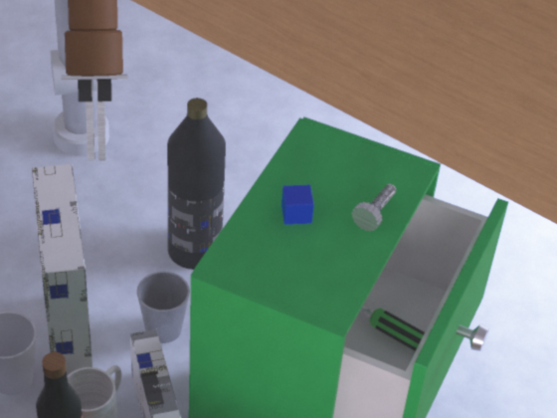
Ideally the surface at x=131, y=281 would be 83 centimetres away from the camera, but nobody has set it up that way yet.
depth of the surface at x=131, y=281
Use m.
~2.05 m
